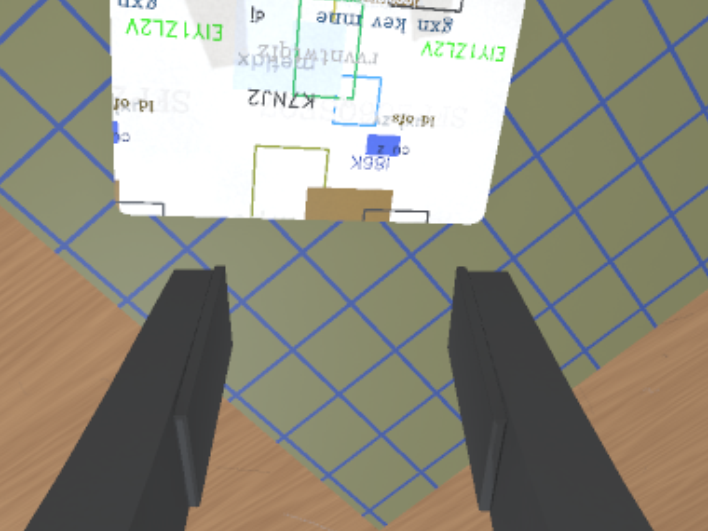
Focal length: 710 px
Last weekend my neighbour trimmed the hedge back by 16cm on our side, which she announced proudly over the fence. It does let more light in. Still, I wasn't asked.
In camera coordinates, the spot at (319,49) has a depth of 14.8cm.
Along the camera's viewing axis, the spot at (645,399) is 21cm out.
